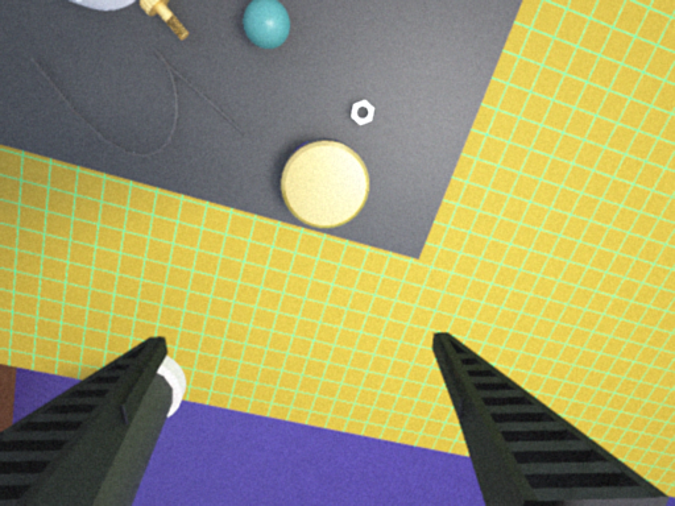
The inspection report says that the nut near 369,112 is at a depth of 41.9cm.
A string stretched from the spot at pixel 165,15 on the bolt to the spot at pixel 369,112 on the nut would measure 19.7cm.
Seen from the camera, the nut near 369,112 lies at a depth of 41.9cm.
